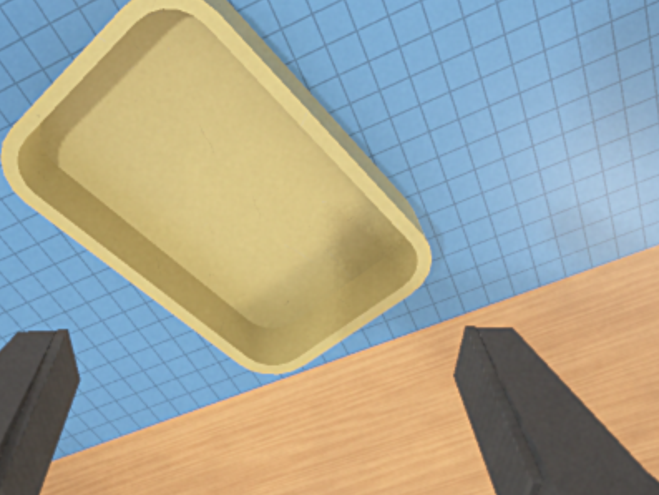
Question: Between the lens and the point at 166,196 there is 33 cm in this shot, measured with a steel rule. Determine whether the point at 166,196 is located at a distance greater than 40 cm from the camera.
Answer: No.

